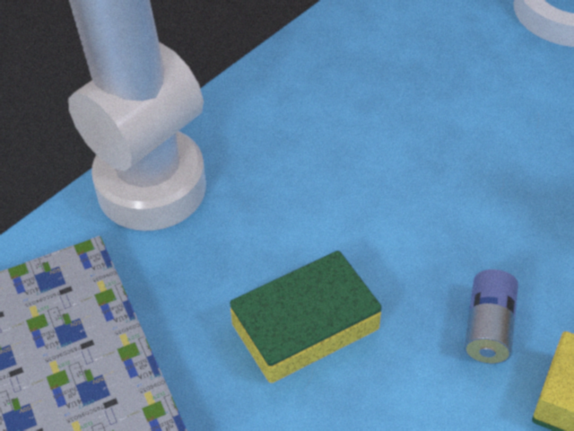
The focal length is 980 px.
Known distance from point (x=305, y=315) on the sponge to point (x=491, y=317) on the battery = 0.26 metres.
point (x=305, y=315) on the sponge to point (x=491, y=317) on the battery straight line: 0.26 metres.
